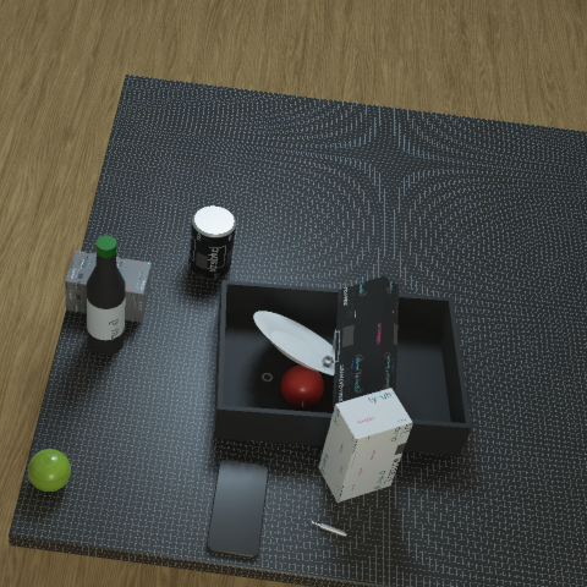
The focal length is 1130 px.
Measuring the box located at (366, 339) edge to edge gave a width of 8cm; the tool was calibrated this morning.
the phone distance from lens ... 140cm
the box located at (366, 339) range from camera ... 145cm
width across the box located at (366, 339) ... 8cm
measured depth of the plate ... 155cm
